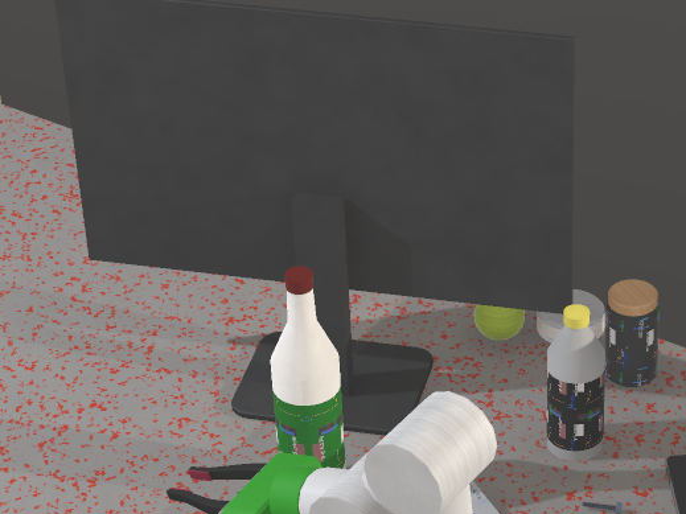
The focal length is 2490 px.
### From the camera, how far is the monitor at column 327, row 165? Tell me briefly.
Somewhere near 2.83 meters.

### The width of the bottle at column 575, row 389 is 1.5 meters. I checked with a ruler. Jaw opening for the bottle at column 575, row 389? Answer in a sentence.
About 0.07 meters, going by the photo. Is 1.5 meters a typo?

